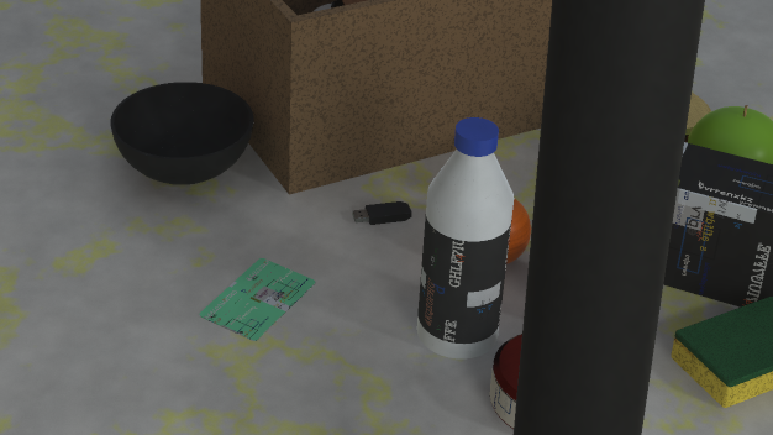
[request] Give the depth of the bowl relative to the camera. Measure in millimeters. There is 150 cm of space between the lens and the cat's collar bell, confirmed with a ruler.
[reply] 1297
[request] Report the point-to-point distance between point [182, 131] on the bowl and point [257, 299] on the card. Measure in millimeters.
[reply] 235
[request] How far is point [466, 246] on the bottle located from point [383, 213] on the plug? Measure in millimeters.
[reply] 200
